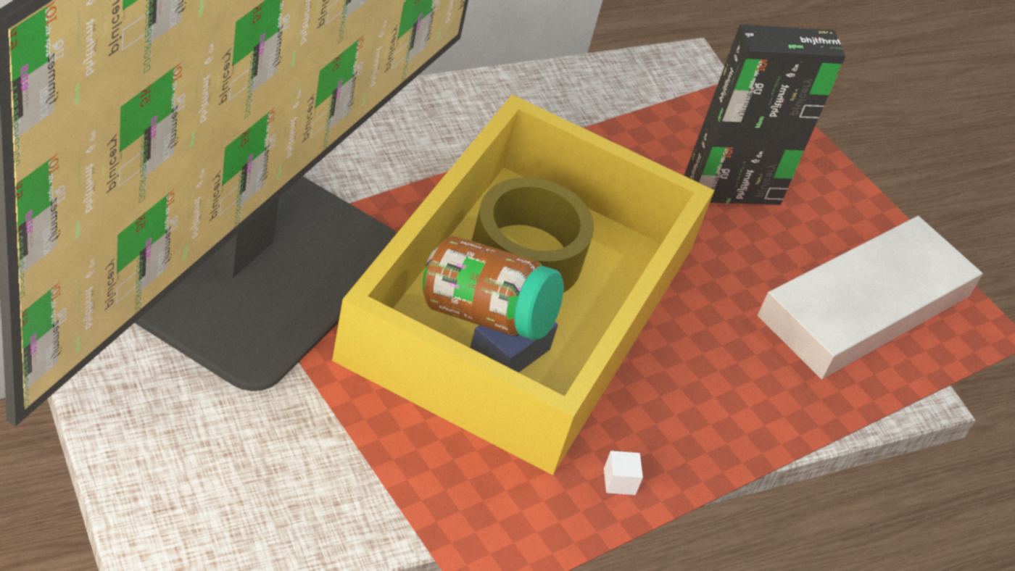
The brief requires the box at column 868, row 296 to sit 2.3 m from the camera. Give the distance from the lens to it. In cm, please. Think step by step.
True span ~ 8.9 cm
Endpoints: (846, 252), (894, 338)
Span in pixels = sqrt((894 - 846)**2 + (338 - 252)**2) = 98 px
Focal length ~ 1650 px
Depth = focal length * true span / span in pixels = 1650 * 8.9 / 98 = 149.8 cm
